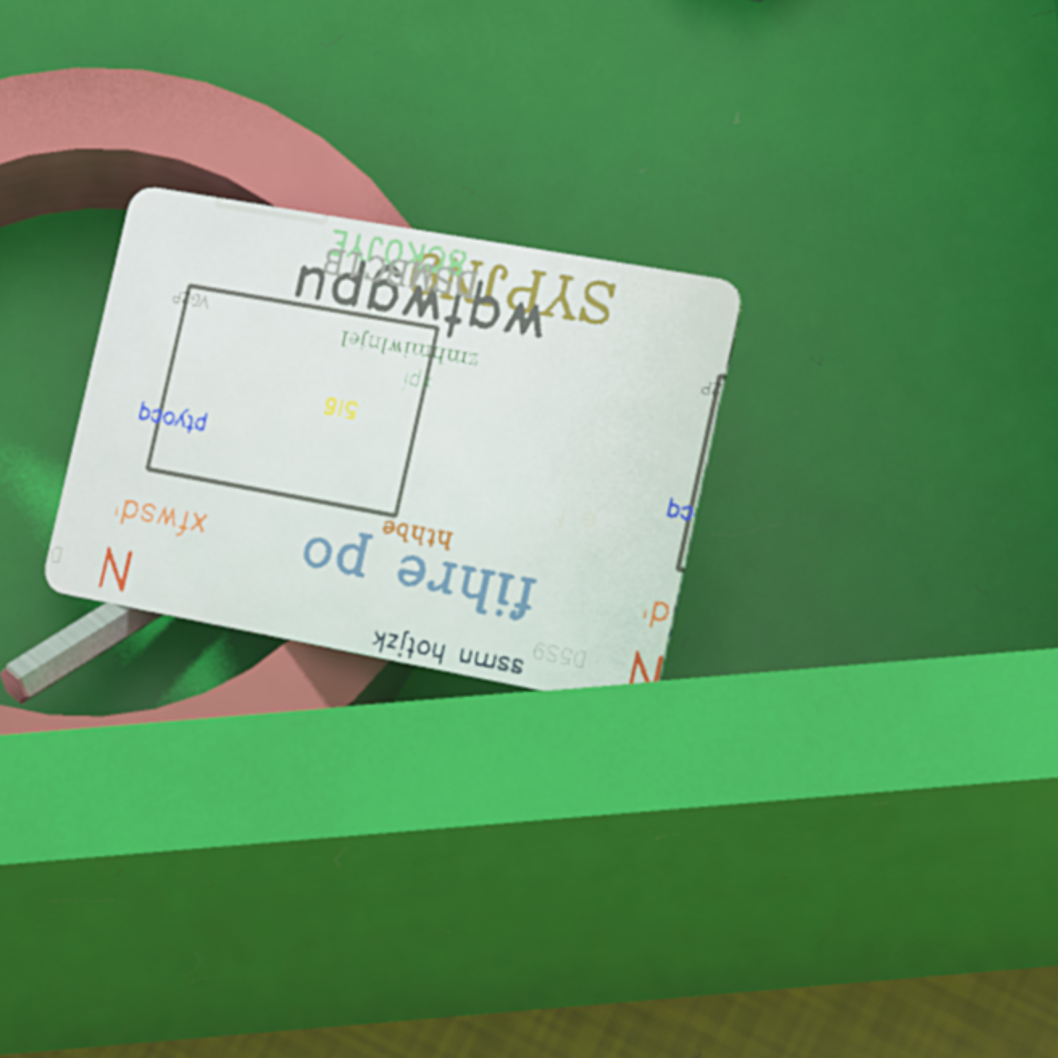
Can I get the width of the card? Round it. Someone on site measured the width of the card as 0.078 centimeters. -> It looks closer to 5 centimeters, so I'd double-check that 0.078 centimeters.
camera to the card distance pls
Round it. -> 61 centimeters
